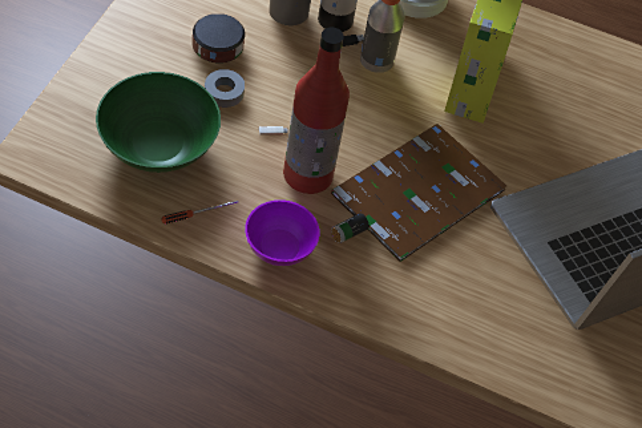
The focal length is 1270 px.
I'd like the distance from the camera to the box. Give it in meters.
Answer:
1.87
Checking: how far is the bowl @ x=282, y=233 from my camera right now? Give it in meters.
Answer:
1.84
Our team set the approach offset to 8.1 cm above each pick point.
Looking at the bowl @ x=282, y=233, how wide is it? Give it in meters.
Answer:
0.1
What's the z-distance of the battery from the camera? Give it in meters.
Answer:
1.83
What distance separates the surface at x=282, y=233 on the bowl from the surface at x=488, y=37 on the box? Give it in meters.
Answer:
0.42
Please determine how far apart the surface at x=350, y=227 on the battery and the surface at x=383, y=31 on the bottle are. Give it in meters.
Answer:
0.34
